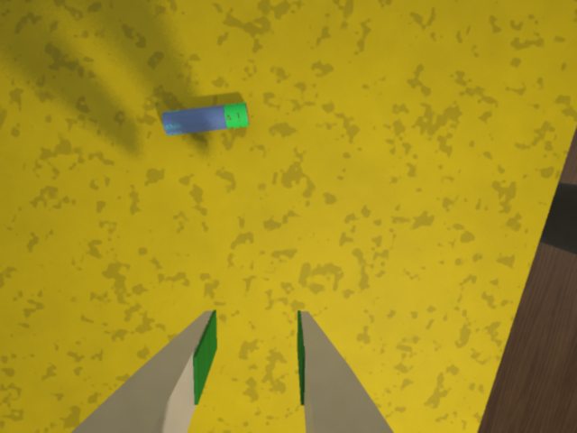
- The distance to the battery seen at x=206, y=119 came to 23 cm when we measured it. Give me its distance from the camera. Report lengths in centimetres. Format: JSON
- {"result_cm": 23}
